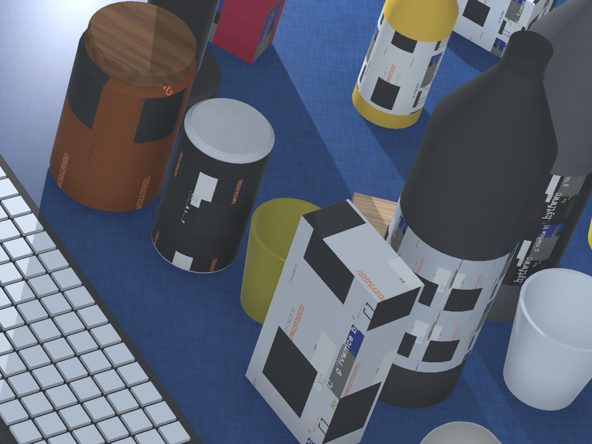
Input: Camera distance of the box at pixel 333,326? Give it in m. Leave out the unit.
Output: 1.63
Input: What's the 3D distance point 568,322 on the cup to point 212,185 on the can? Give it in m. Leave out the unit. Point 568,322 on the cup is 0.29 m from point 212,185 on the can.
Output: 0.29
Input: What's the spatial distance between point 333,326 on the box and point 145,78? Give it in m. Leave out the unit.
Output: 0.24
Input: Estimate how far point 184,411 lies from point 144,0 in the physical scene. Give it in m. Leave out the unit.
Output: 0.44
